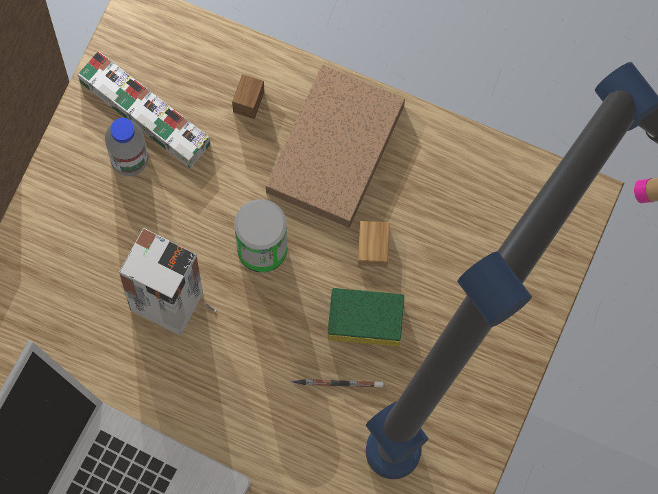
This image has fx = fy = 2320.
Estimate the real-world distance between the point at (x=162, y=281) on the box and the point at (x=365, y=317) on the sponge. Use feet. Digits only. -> 1
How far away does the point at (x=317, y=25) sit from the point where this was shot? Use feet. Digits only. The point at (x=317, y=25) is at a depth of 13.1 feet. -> 13.1
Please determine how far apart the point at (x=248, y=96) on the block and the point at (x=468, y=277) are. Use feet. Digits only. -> 2.5
